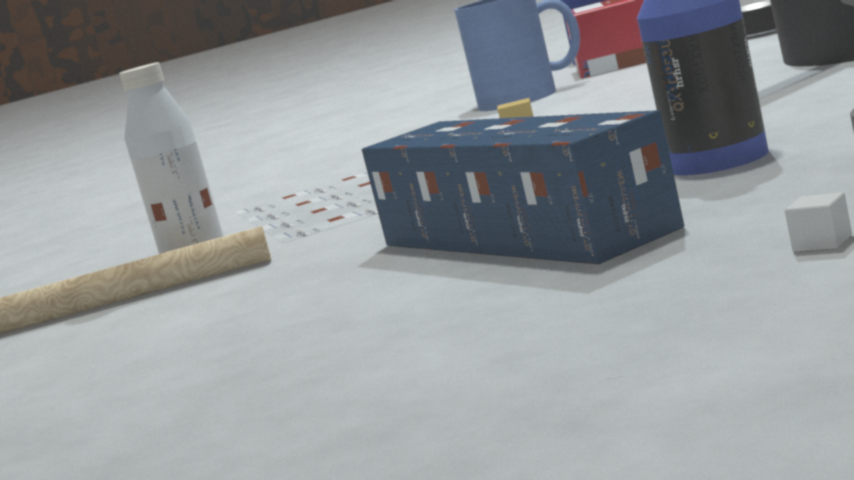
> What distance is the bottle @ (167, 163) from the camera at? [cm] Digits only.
103.7
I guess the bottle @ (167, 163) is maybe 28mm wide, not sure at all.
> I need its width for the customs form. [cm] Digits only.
5
